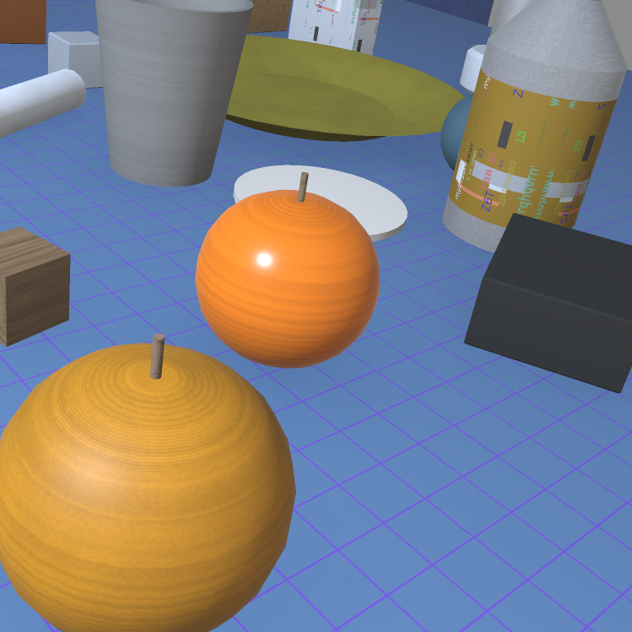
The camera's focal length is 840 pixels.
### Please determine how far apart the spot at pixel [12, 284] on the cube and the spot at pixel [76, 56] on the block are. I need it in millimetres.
318

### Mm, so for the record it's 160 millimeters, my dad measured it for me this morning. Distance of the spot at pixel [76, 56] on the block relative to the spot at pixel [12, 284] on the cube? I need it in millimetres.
160

